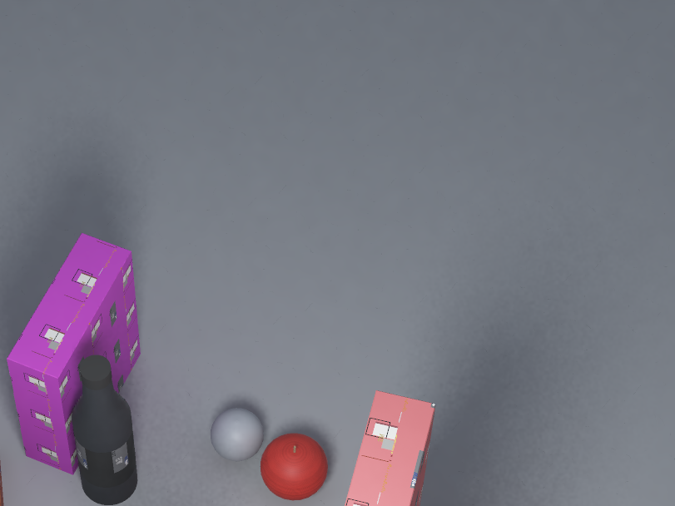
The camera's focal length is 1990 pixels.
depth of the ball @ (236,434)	209 cm
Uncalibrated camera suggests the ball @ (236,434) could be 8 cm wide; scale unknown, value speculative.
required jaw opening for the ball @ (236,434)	6 cm
